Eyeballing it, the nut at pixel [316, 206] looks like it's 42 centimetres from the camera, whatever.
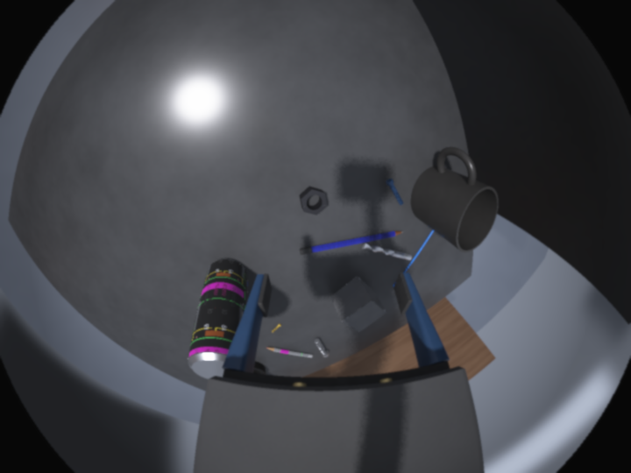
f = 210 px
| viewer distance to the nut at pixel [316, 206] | 23 centimetres. |
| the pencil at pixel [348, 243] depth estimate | 26 centimetres. |
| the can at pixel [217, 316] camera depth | 16 centimetres. |
